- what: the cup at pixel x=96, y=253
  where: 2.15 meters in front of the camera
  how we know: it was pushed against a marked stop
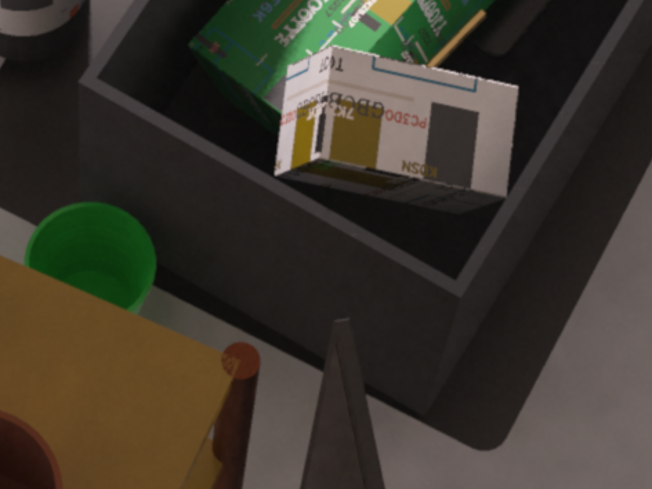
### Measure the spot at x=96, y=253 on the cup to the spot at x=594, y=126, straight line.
0.36 meters

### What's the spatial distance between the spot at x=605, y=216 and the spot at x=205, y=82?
0.3 meters

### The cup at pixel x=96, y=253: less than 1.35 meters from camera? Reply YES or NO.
NO

